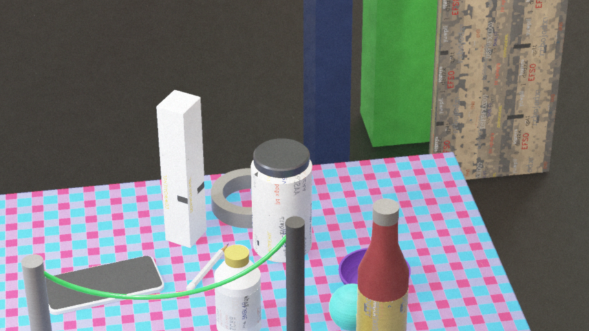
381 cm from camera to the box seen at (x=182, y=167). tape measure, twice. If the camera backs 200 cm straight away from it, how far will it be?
581 cm
